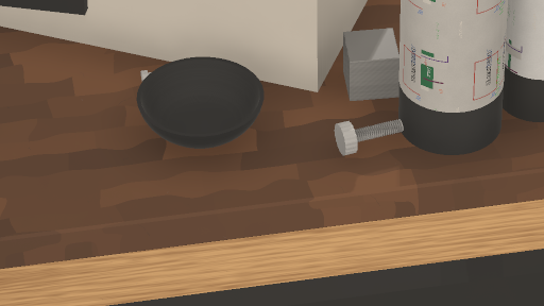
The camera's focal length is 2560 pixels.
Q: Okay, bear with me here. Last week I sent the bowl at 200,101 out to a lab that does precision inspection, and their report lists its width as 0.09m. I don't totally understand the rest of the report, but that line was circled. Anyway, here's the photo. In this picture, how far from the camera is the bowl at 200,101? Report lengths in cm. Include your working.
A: Physical span ~ 9.0 cm (your figure)
Edges: (137, 102), (261, 102)
Apparent span = 261 - 137 = 124 px
Depth = focal length * physical span / apparent span = 2560 * 9.0 / 124 = 185.8 cm
